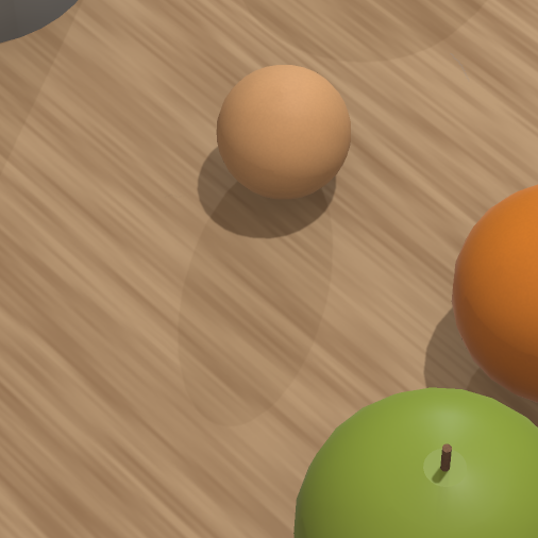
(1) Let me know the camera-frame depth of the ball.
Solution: 720 mm
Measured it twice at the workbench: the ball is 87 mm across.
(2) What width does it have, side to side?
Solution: 87 mm
